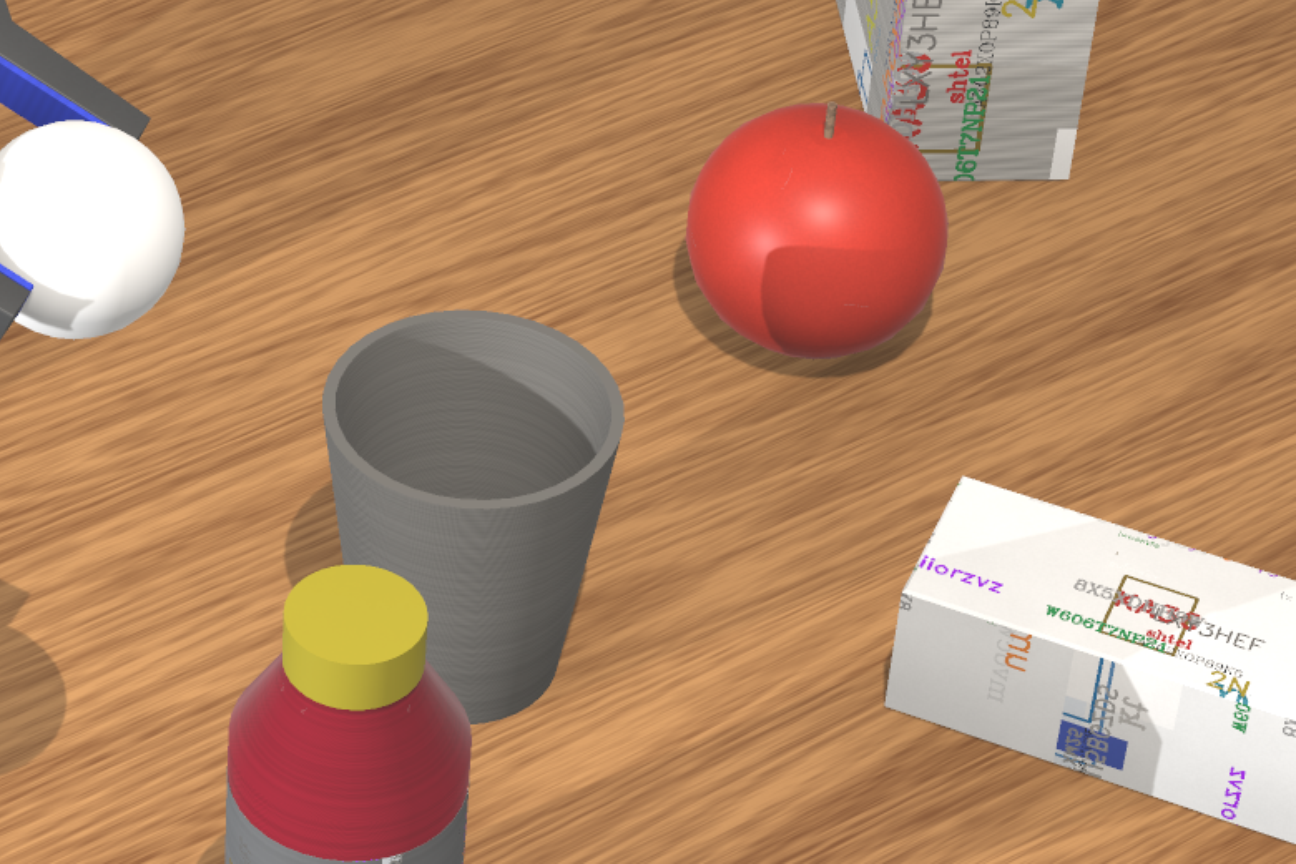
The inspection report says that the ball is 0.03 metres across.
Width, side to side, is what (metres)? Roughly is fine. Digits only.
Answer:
0.03
